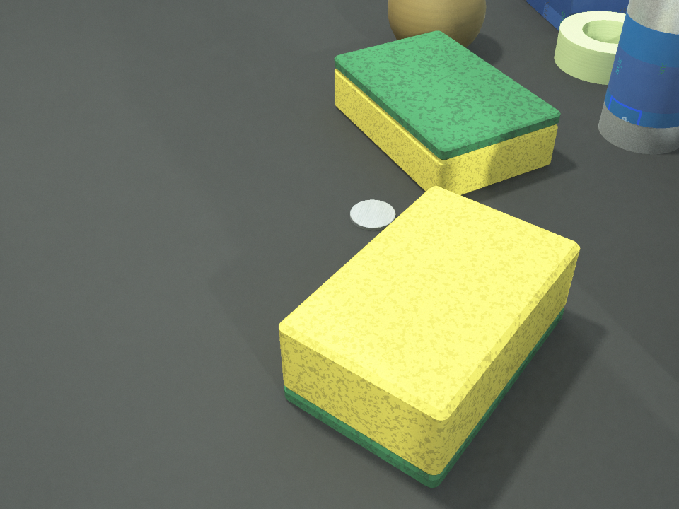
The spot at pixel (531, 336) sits 257 mm from the camera.
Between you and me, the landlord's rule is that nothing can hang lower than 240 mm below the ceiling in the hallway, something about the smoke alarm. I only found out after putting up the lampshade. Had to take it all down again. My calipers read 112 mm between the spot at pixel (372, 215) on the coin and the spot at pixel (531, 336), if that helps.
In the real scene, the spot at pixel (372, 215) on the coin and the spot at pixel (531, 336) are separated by 112 mm, point to point.
